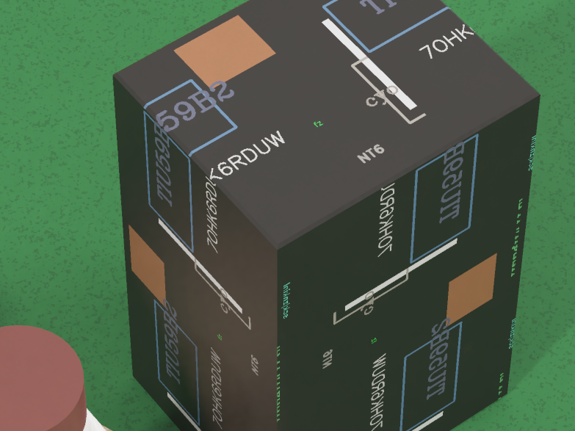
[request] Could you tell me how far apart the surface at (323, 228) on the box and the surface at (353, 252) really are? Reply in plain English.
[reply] approx 1.8 cm
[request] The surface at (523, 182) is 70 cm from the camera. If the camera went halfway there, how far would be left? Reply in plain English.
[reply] That would be 35 cm.
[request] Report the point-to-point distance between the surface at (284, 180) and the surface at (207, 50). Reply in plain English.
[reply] I get 4.3 cm.
